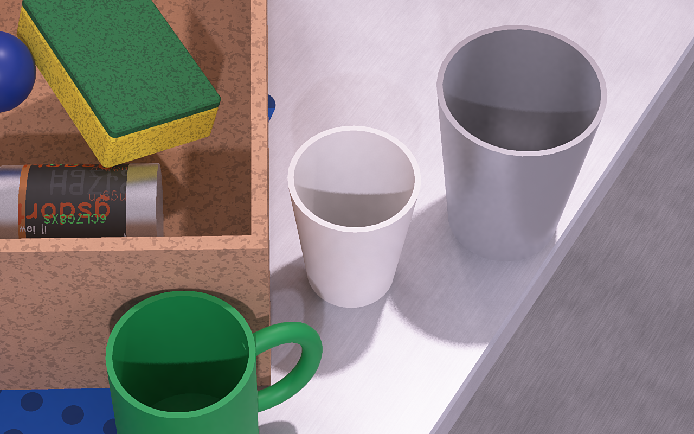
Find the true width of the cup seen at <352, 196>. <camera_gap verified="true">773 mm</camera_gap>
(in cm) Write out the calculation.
Distance from the camera ~ 77.3 cm, as given
Opposite edges: (297, 228), (415, 203)
Size in the image = sqrt((415 - 297)**2 + (228 - 203)**2) = 121 px
Focal length ~ 1840 px
Real size = distance from the camera * size in the image / focal length = 77.3 * 121 / 1840 = 5.1 cm
